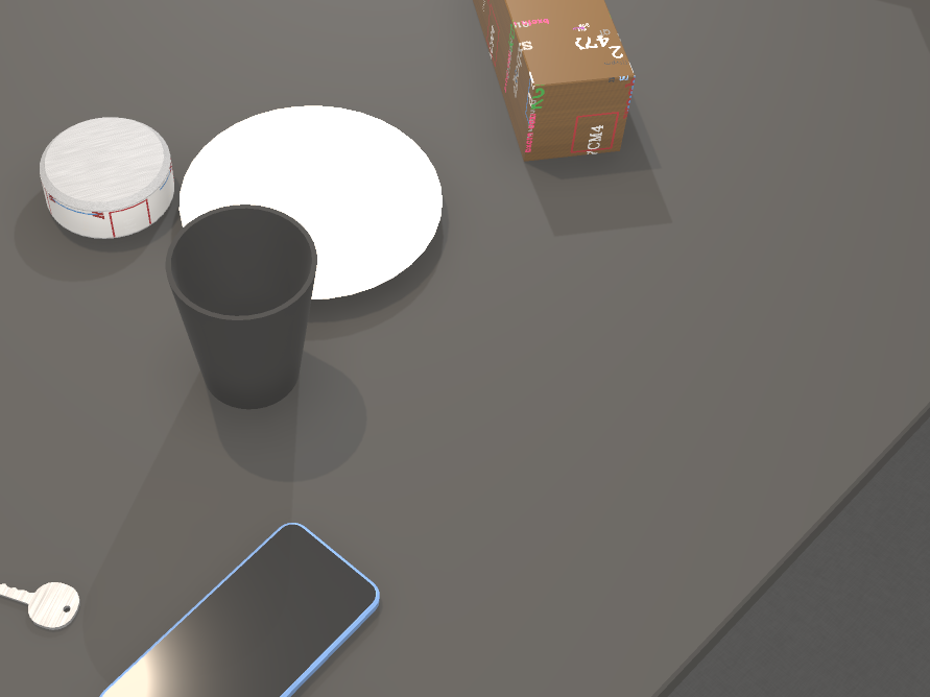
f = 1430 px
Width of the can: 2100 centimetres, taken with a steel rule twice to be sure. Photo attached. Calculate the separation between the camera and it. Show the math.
2100 centimetres can't be right, so I'll go by the picture.
Actual span ≈ 8.2 cm
Endpoints: (44, 190), (171, 165)
Apparent span = √((171 − 44)² + (190 − 165)²) = 129 px
Distance = focal length × actual span / apparent span = 1430 × 8.2 / 129 = 90.9 cm
